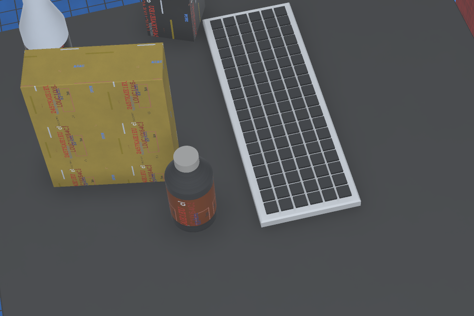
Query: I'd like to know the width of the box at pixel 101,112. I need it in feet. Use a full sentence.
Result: In reality, the box at pixel 101,112 is 0.6 ft wide.
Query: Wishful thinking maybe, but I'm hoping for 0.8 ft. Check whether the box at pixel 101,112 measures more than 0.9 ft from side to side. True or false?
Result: False.
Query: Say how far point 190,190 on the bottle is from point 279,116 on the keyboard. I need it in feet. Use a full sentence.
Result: The vector from point 190,190 on the bottle to point 279,116 on the keyboard has a length of 0.7 ft.
